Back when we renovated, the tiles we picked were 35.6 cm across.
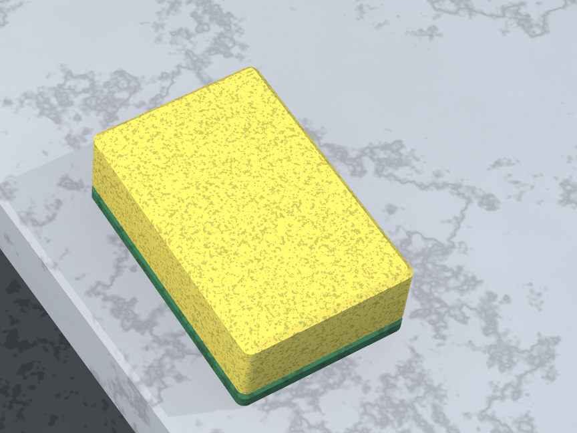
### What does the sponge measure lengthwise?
around 9.8 cm

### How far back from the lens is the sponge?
around 72.4 cm

